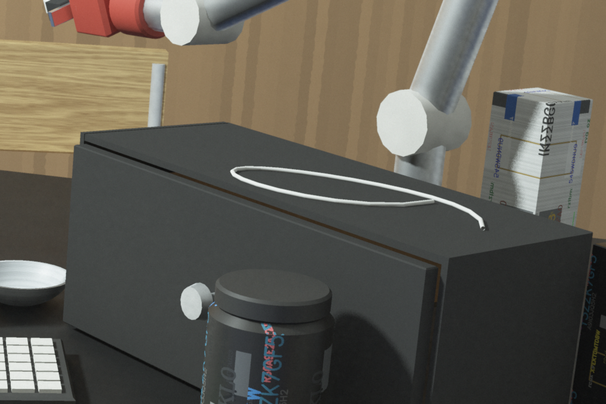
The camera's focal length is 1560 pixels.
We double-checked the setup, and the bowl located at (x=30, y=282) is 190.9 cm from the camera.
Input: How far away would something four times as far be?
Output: Going by the figure you gave, it's 763.6 cm.
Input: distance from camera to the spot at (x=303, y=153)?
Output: Depth: 175.1 cm.
